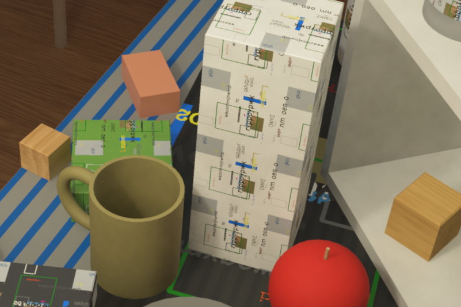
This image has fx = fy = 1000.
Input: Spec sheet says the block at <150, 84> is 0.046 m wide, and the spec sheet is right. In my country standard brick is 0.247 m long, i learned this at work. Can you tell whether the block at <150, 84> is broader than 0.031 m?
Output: yep
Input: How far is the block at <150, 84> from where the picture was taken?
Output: The depth is 0.987 m.
